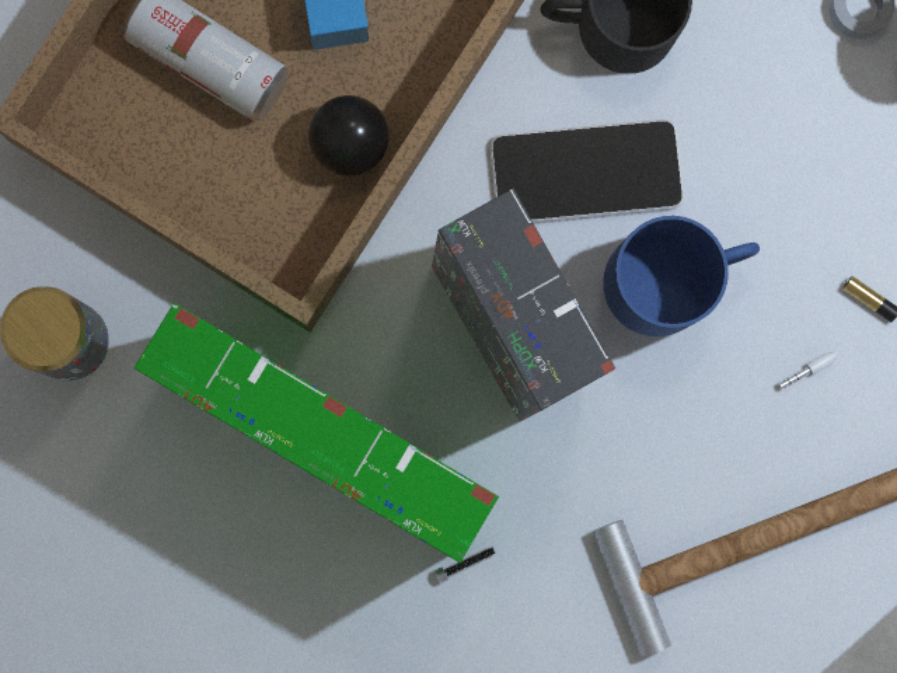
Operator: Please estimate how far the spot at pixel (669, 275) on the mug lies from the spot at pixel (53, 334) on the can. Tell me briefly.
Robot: About 1.7 feet, straight-line.
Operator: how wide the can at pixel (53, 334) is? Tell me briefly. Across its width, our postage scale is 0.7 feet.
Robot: roughly 0.2 feet
